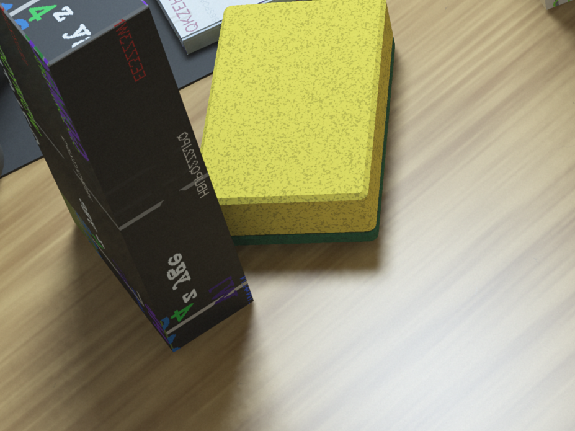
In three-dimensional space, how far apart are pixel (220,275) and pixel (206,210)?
approximately 4 cm

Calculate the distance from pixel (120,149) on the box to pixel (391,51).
approximately 19.4 cm

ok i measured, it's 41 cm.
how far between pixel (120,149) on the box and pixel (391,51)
41 cm

